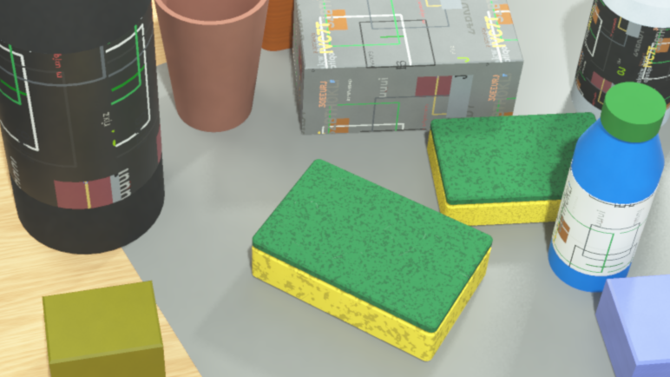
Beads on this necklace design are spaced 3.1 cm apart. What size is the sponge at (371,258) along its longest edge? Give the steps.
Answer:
Distance ≈ 72.9 cm
Endpoints: (276, 208), (467, 302)
Span in the image = √((467 - 276)² + (302 - 208)²) = 213 px
Focal length ≈ 1340 px
Actual span = distance × span in the image / focal length = 72.9 × 213 / 1340 = 11.6 cm
